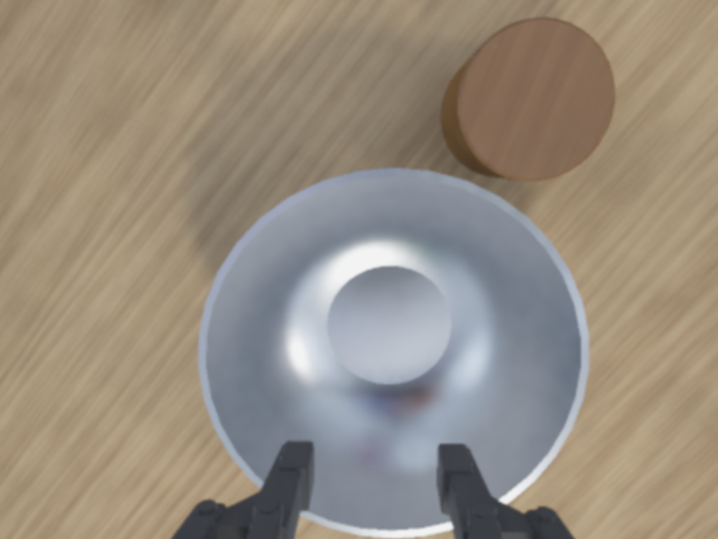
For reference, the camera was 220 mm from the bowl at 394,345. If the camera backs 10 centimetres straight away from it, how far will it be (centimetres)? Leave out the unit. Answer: 32
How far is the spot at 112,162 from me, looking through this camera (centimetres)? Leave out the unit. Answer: 21.2
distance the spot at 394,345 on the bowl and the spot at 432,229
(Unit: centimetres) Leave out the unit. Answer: 5.2
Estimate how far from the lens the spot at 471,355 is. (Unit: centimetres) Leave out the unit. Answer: 21.7
